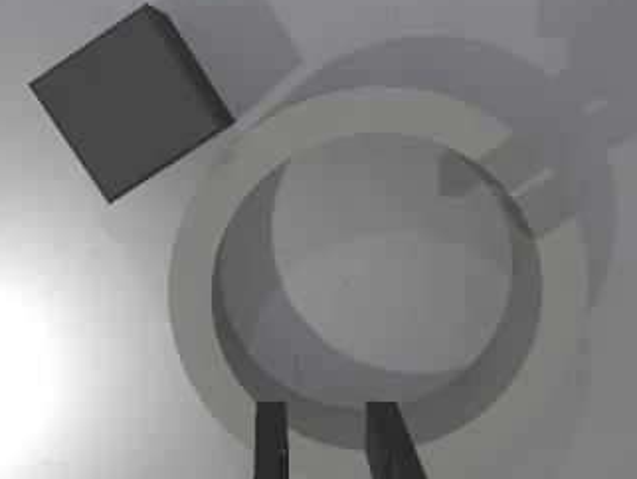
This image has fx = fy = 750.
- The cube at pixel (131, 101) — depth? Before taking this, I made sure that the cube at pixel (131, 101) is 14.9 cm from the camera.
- 14.9 cm
